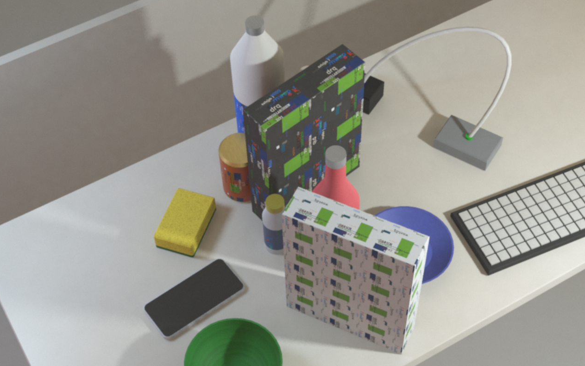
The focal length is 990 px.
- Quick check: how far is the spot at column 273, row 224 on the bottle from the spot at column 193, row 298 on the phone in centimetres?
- 18 cm or so.
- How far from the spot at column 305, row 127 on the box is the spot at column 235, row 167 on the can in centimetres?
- ~16 cm
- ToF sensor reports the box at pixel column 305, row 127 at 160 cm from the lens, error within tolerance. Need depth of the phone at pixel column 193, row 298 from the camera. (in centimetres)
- 166 cm from the camera.
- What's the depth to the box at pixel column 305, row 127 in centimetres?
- 160 cm, as you mentioned.
